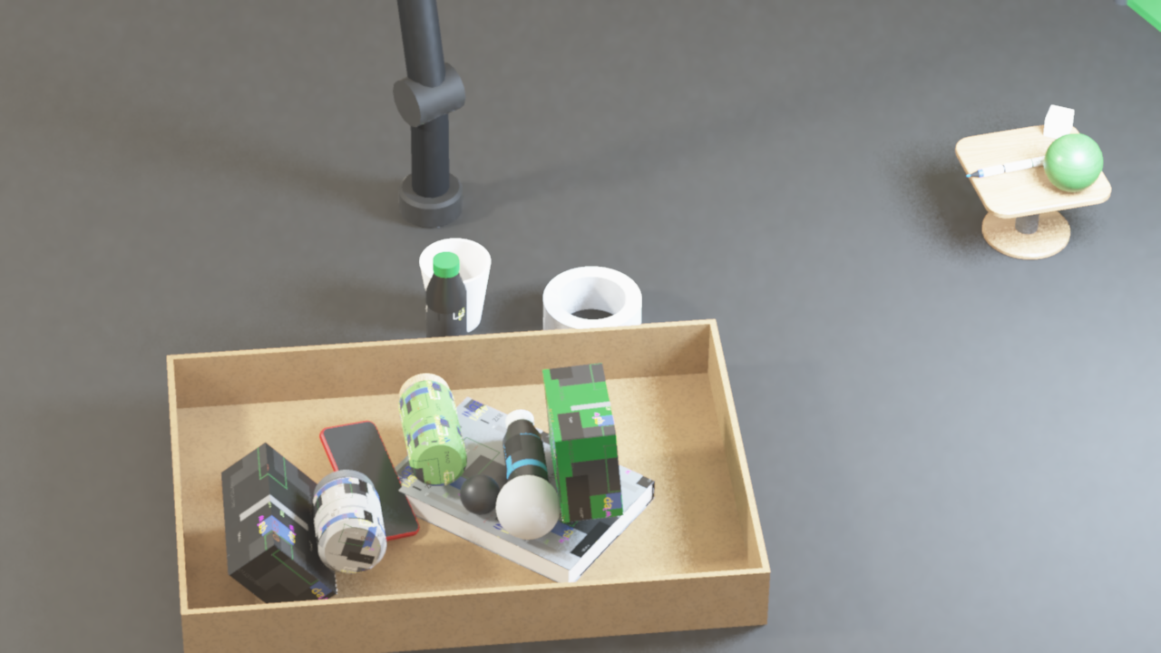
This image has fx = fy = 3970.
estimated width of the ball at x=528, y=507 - 0.06 m
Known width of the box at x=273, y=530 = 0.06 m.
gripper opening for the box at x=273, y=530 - 0.06 m
